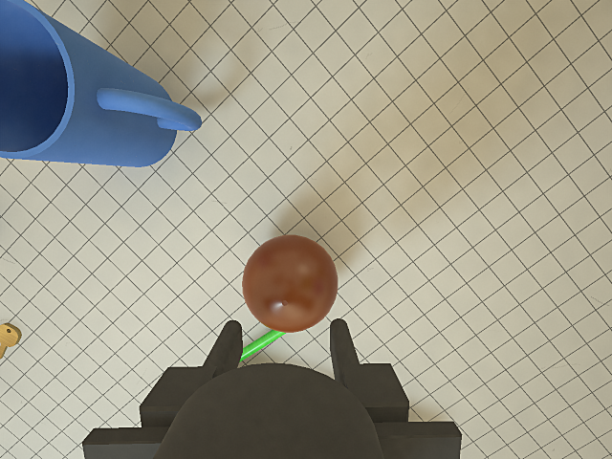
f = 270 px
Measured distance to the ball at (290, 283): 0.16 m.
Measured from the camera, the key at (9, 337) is 0.25 m away.
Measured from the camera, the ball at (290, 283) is 0.16 m away.
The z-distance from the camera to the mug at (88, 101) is 0.13 m.
